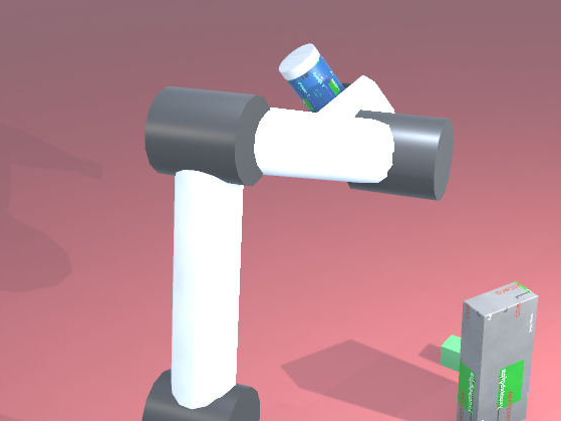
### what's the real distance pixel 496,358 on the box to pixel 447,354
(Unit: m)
around 0.179 m

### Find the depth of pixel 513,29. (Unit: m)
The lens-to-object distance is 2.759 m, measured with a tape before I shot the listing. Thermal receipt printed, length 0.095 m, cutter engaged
2.759 m

